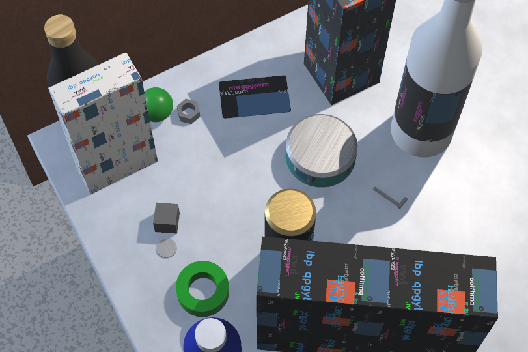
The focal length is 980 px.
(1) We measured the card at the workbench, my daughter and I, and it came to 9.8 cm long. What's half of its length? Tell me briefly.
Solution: Going by the figure you gave, it's 4.9 cm.
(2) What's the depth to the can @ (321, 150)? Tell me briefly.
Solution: Depth: 134.2 cm.
